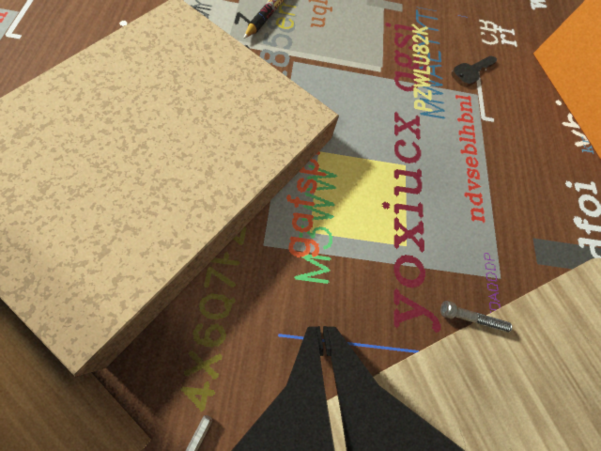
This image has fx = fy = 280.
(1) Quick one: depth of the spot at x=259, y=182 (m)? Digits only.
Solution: 0.152
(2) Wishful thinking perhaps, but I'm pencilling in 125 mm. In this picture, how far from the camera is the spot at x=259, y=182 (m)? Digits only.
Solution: 0.152
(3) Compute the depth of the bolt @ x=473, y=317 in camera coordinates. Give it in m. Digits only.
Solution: 0.156
